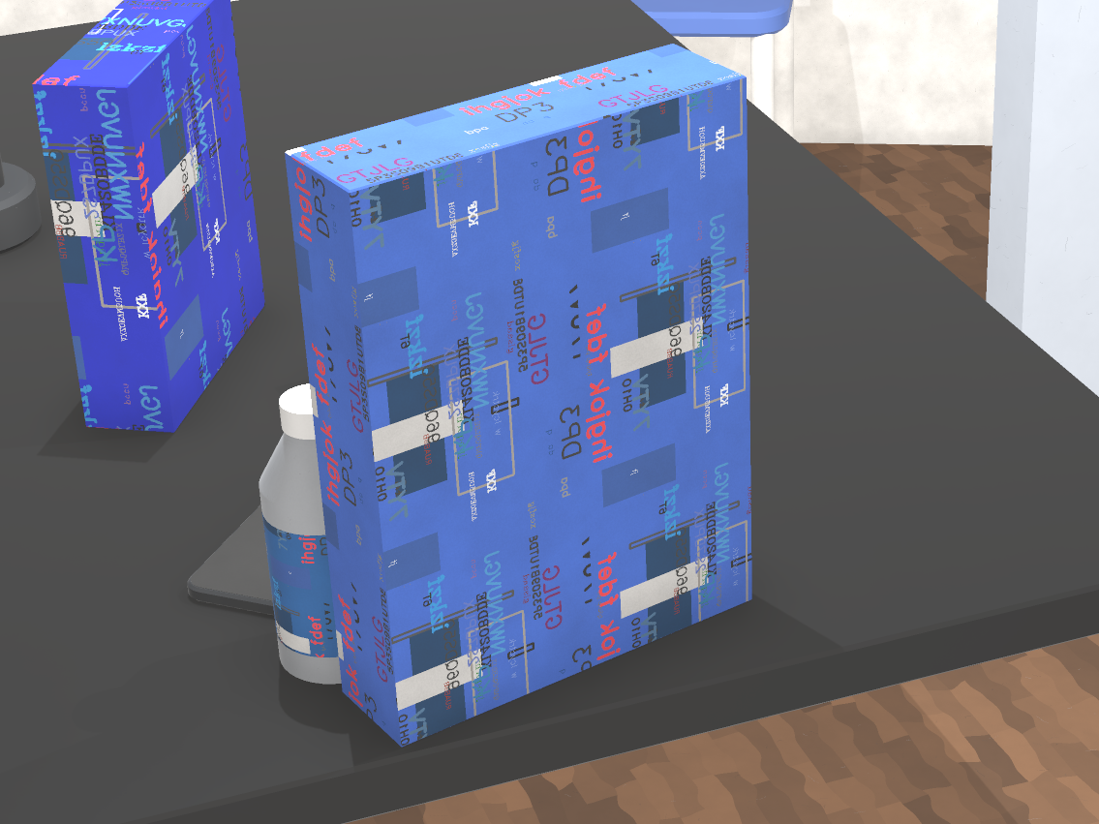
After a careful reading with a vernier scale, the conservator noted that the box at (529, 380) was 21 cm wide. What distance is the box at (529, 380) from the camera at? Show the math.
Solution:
Actual span: about 21.0 cm (as stated)
Edges: (313, 419), (749, 372)
Span in pixels = sqrt((749 - 313)^2 + (419 - 372)^2) = 439 px
Focal length: about 2470 px
Depth = focal length * actual span / span in pixels = 2470 * 21.0 / 439 = 118.2 cm
